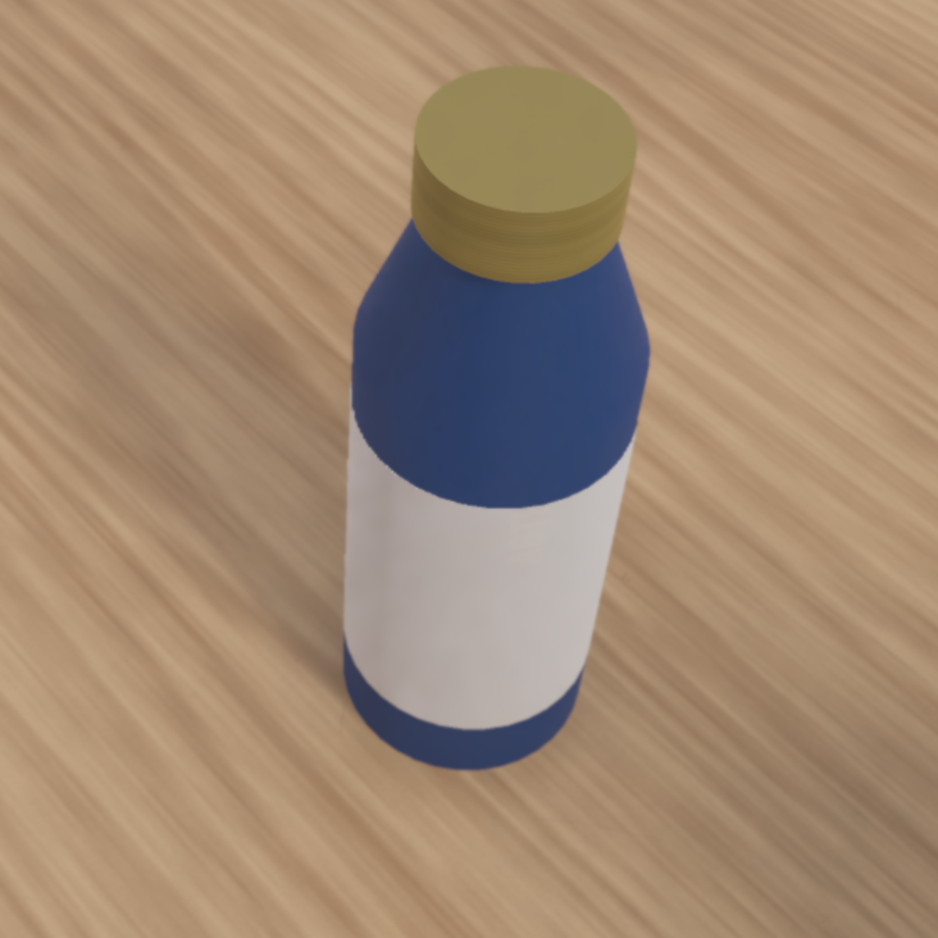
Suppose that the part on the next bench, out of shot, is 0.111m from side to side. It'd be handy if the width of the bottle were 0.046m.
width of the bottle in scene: 0.043m
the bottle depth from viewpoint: 0.257m
